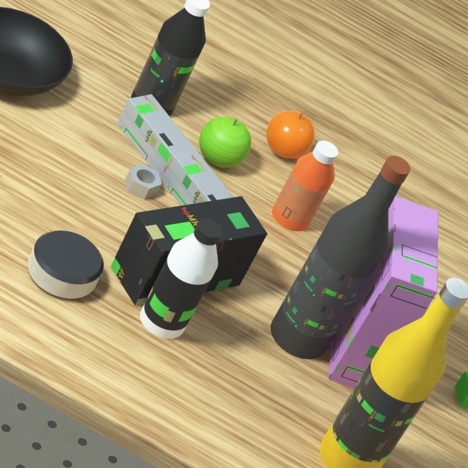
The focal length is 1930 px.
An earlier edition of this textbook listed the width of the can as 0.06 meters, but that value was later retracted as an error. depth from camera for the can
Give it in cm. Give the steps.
True span ≈ 8.3 cm
Opposite edges: (32, 250), (98, 278)
Span in the image = √((98 - 32)² + (278 - 250)²) = 72 px
Distance = focal length · true span / span in the image = 1930 · 8.3 / 72 = 222.5 cm
